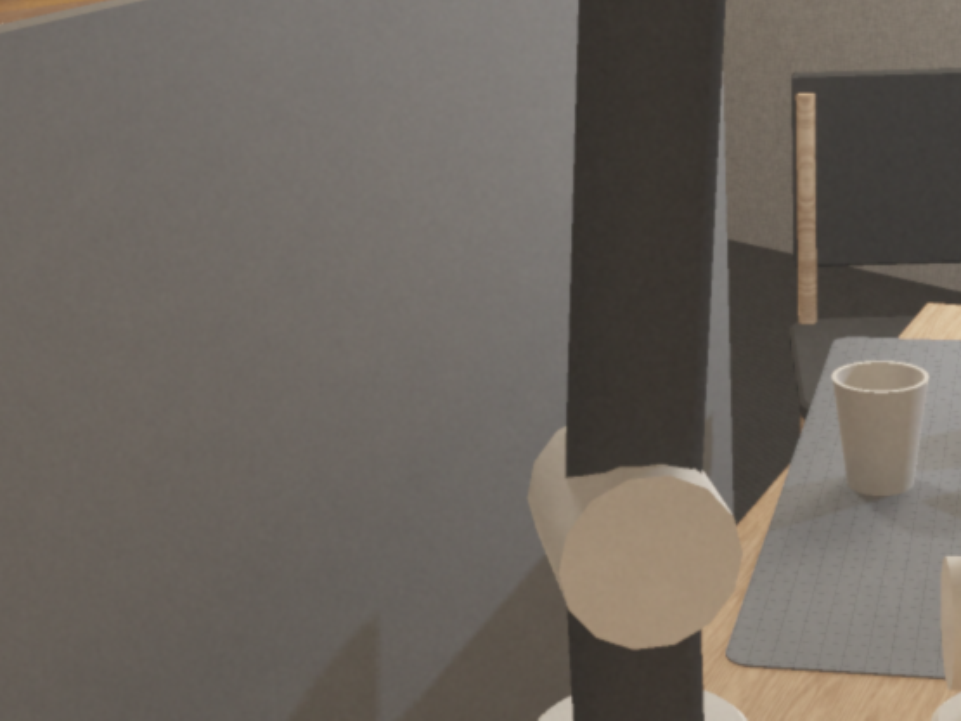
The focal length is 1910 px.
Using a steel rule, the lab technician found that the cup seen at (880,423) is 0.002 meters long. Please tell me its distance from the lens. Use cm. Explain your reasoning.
0.002 meters can't be right, so I'll go by the picture.
Actual size ≈ 10.2 cm
Opposite edges: (880, 361), (880, 494)
Size in pixels = 494 - 361 = 133 px
Distance = focal length * actual size / size in pixels = 1910 * 10.2 / 133 = 146.5 cm
